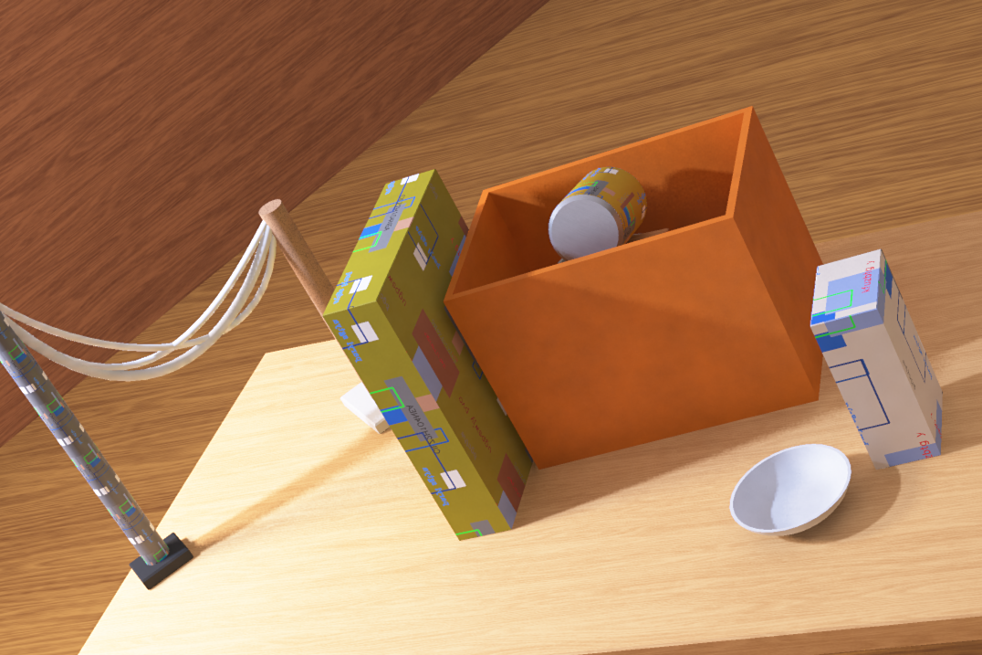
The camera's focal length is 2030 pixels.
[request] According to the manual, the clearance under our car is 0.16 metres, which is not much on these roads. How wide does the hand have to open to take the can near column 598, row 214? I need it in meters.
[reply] Approximately 0.07 metres
